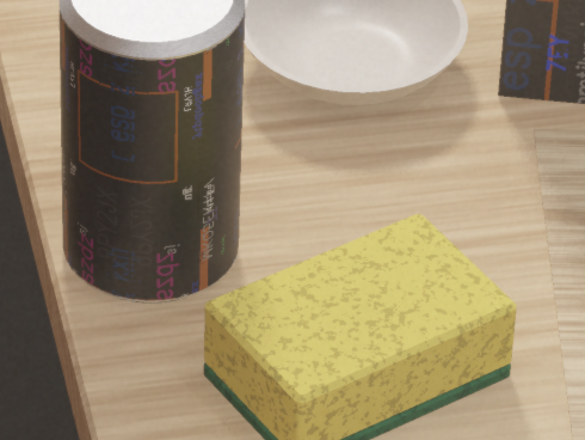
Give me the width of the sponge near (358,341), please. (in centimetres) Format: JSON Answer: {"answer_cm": 7}
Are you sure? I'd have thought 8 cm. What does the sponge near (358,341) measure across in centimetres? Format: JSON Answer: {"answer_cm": 7}
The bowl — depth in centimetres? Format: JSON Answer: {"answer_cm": 148}
